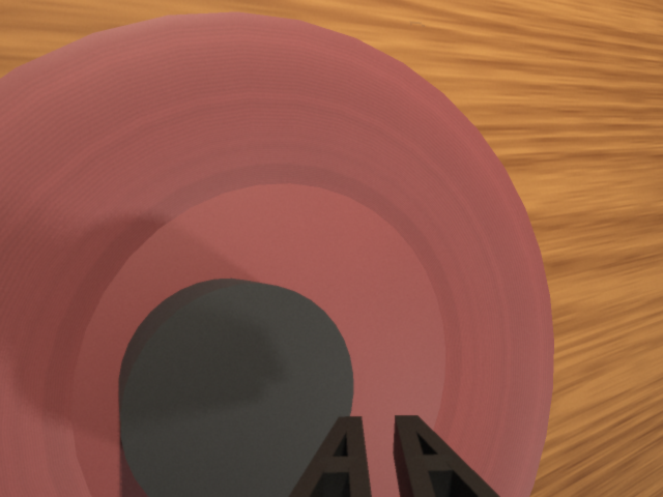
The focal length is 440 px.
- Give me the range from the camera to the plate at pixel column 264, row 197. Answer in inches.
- 5 inches
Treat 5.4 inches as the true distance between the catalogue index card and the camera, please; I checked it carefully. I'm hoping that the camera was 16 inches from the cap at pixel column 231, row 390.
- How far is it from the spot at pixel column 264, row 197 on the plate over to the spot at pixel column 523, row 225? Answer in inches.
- 3.8 inches
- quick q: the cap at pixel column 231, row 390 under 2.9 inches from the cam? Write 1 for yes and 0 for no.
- 0
